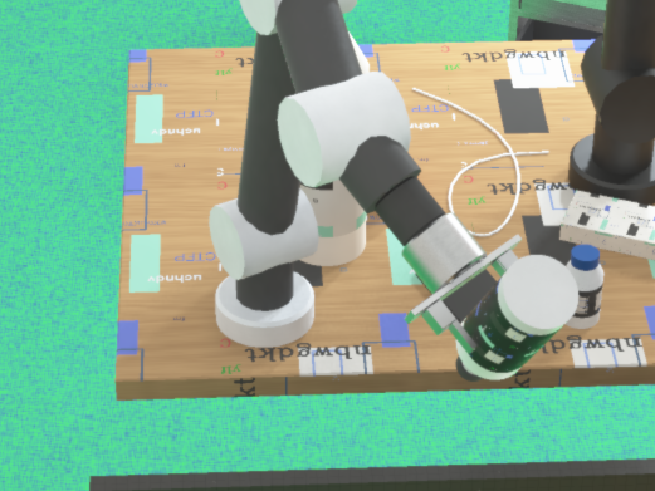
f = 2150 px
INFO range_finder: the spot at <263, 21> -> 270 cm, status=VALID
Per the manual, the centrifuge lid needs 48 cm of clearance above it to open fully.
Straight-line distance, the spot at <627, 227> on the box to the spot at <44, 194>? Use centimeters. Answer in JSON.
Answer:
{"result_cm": 243}
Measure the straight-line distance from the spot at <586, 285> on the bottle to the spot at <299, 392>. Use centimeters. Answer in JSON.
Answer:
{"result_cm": 44}
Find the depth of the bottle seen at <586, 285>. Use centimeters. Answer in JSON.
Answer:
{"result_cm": 310}
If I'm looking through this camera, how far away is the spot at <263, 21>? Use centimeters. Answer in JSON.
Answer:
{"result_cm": 270}
